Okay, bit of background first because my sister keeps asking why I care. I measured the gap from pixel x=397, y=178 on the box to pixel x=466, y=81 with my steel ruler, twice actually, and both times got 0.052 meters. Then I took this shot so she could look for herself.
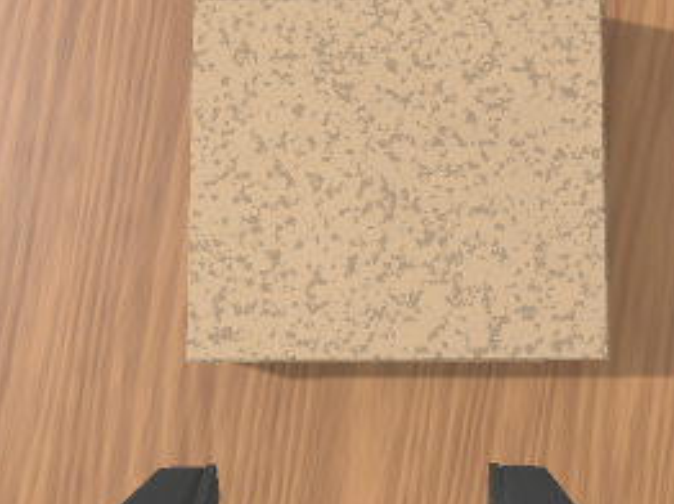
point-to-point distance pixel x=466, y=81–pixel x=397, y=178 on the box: 0.052 meters
